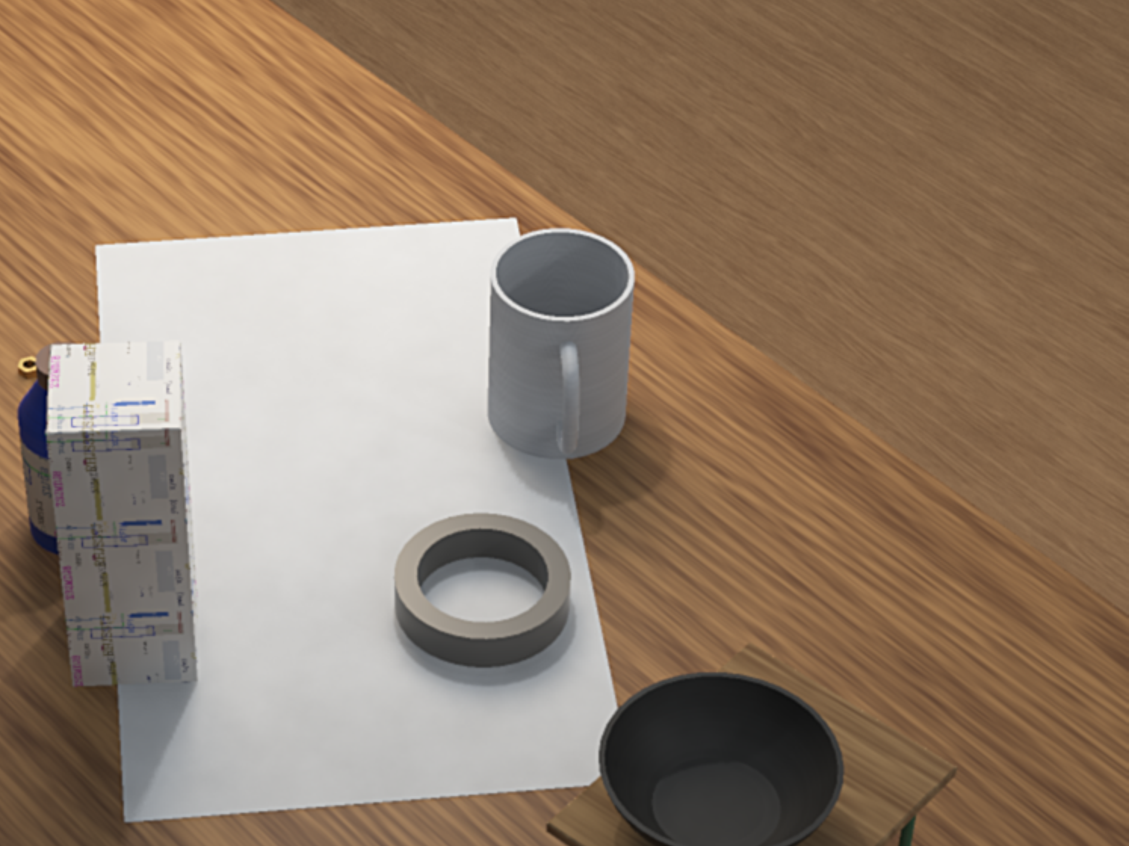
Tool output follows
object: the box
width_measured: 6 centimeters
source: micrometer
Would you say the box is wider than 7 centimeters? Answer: No
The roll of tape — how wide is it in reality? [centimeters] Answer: 8
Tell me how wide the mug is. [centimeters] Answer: 7
